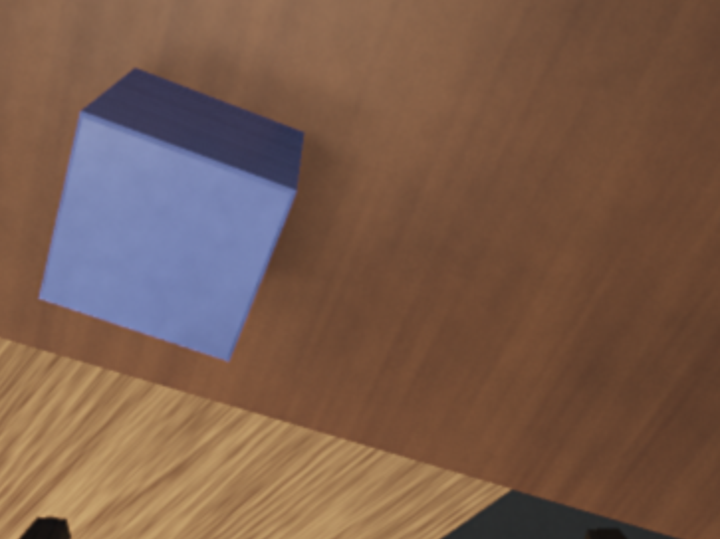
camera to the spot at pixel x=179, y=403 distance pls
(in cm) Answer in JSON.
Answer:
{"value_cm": 19.5}
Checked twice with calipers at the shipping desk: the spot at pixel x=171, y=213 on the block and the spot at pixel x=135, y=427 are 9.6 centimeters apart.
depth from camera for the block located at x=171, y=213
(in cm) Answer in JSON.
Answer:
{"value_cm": 12.7}
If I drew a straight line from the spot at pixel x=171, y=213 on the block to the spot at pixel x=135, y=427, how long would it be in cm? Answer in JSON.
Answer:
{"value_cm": 9.6}
